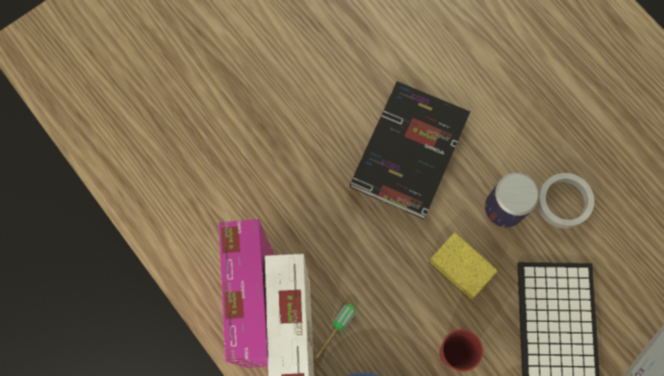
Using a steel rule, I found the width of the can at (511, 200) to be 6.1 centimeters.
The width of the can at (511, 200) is 6.1 centimeters.
